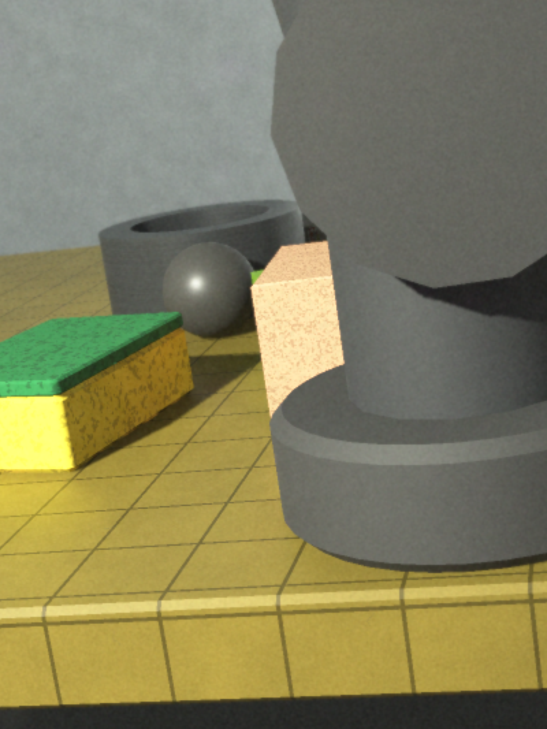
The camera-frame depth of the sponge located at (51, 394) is 18.4 inches.
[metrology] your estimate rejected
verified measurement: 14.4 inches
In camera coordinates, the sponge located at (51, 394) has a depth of 14.4 inches.
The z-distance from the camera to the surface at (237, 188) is 110.4 inches.
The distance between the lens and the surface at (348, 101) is 9.8 inches.
